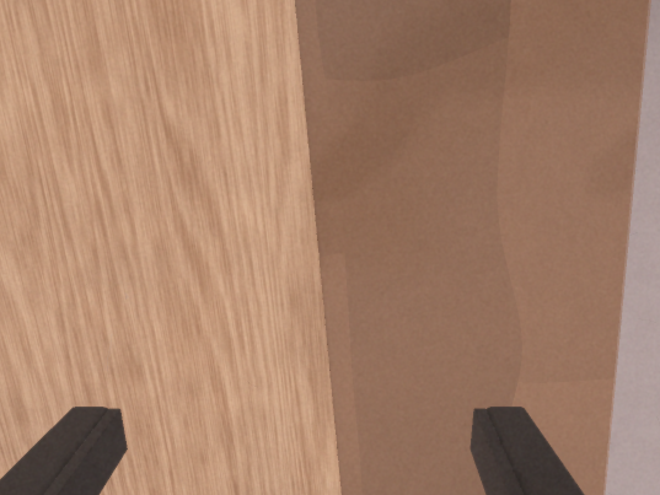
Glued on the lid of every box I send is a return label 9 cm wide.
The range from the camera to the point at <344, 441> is 16 cm.
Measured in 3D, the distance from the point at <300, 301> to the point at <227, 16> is 8.7 cm.
